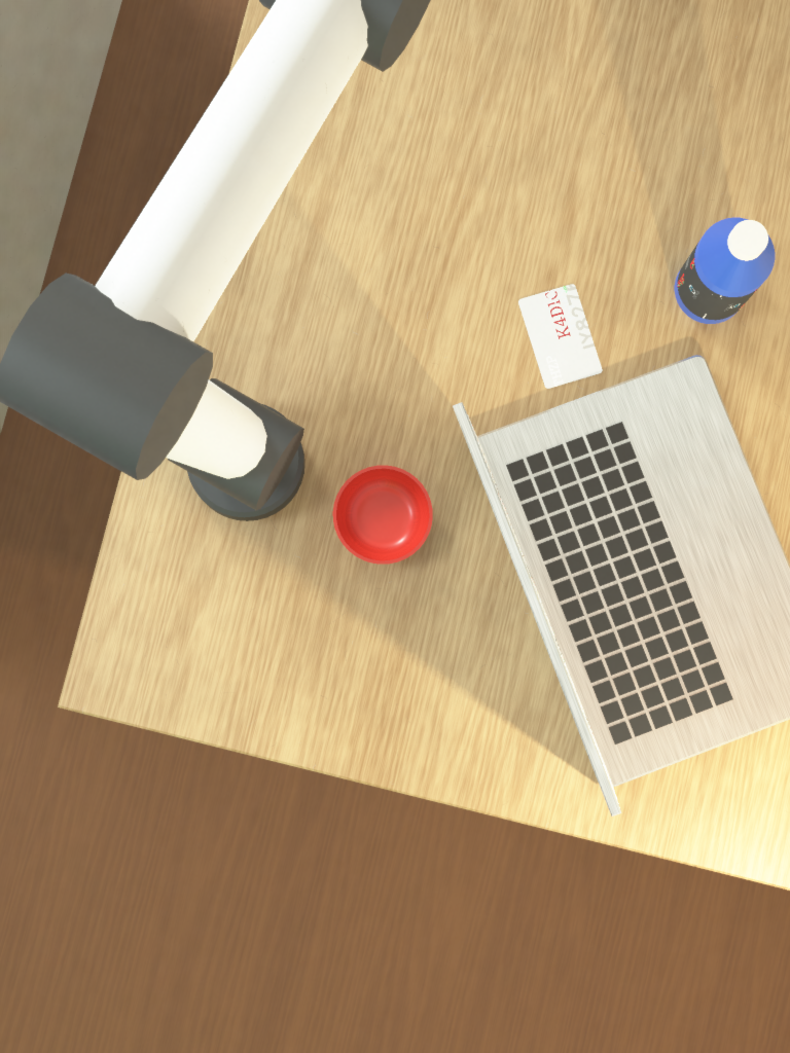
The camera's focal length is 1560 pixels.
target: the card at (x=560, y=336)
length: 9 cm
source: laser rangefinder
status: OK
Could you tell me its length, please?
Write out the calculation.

Actual size ≈ 9.0 cm (given)
Answer: 9.0 cm
